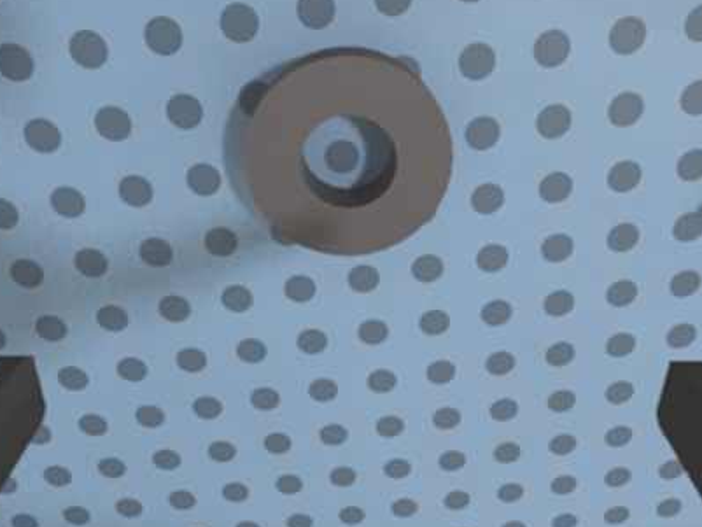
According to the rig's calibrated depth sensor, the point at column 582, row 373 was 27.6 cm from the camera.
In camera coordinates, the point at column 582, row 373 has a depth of 27.6 cm.
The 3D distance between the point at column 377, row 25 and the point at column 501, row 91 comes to 4.9 cm.
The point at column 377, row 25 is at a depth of 20.7 cm.
